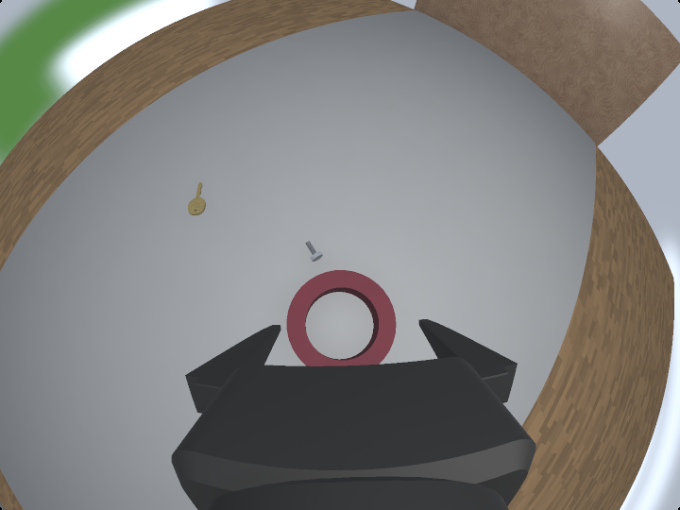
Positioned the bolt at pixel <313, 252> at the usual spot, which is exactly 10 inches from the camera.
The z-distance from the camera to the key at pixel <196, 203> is 10.3 inches.
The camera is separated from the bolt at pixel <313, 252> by 10 inches.
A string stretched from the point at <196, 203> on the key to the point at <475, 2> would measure 35.8 inches.
